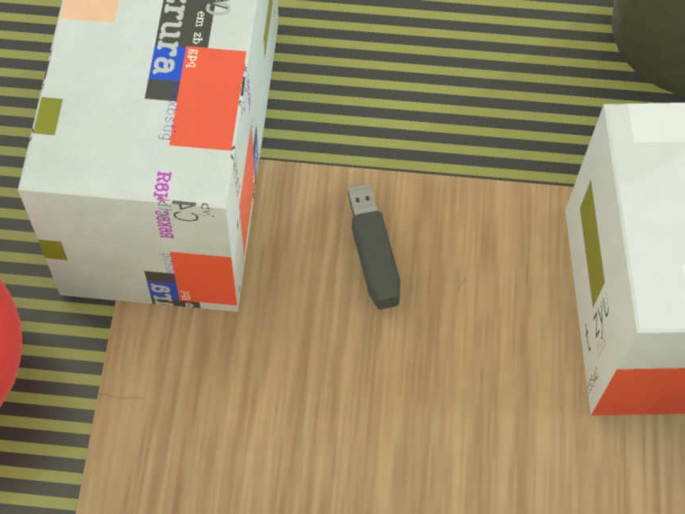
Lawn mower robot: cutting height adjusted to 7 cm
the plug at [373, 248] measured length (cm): 5
